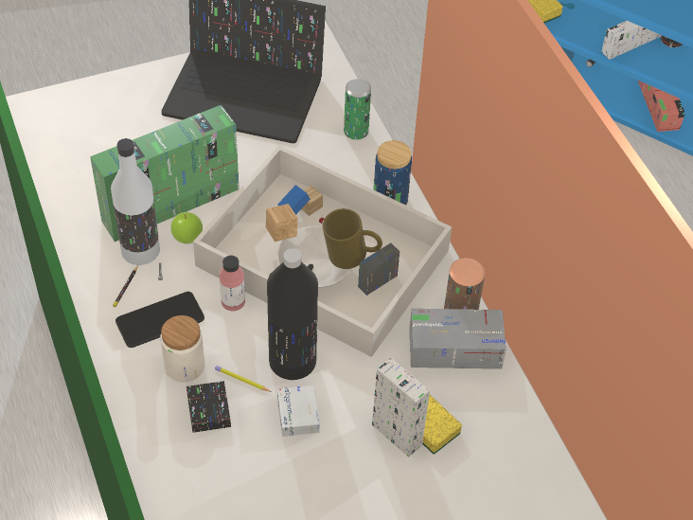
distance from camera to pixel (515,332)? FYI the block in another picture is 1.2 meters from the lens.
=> 3.2 meters
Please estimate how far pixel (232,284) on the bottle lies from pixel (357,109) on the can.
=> 0.51 meters
